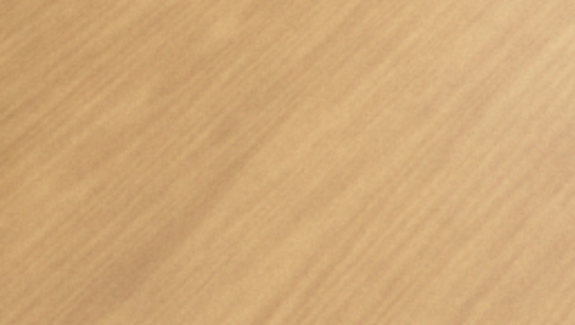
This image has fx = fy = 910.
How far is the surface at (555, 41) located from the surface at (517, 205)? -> 0.062m.
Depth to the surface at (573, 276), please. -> 0.237m.
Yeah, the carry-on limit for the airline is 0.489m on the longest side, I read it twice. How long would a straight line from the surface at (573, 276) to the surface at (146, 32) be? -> 0.178m.
